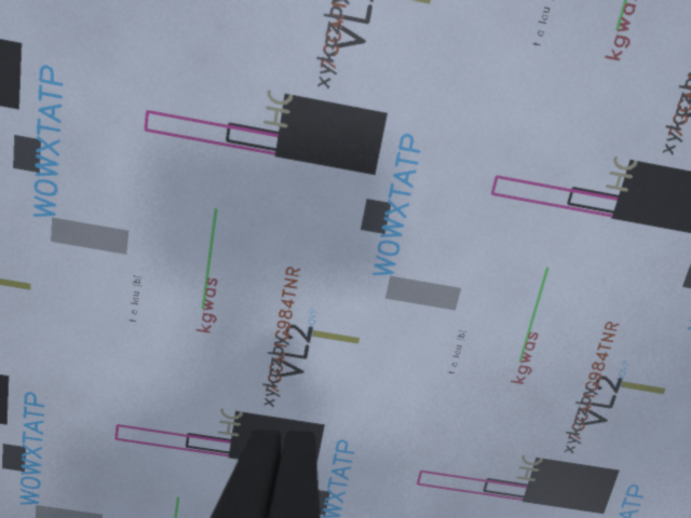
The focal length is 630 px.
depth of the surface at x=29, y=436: 0.187 metres.
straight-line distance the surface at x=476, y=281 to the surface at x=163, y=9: 0.107 metres.
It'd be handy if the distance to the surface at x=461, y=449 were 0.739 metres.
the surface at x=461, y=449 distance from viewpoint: 0.191 metres.
